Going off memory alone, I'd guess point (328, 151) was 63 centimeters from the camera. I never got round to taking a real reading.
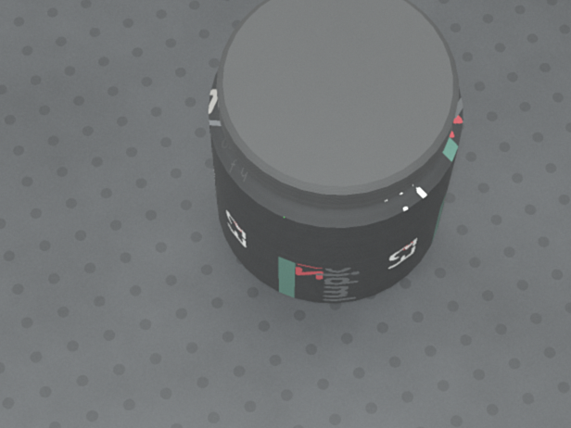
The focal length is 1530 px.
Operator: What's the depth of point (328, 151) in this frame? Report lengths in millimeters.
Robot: 459 millimeters
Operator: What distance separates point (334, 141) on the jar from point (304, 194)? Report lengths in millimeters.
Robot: 18 millimeters
